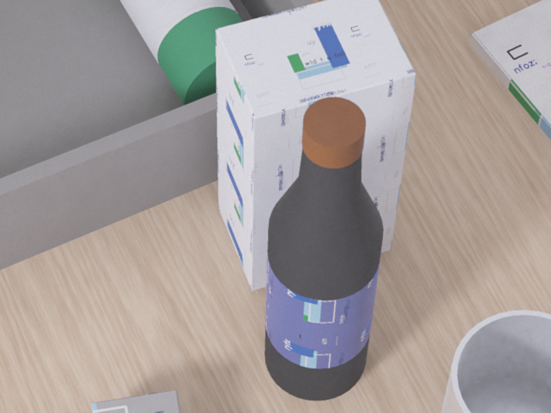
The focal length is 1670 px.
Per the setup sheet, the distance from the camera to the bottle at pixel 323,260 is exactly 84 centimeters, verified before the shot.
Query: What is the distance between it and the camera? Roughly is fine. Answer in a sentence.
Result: You said it's 84 centimeters.
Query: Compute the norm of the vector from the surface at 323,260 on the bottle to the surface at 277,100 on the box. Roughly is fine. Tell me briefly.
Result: 9 centimeters
